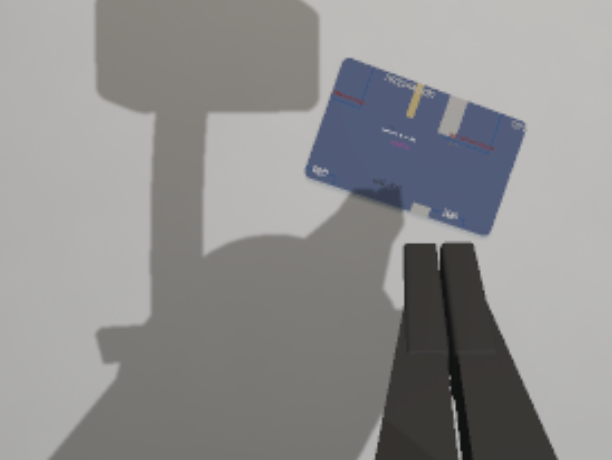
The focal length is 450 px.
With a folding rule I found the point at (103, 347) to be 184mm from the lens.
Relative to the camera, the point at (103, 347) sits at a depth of 184mm.
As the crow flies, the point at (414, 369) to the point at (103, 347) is 136mm.
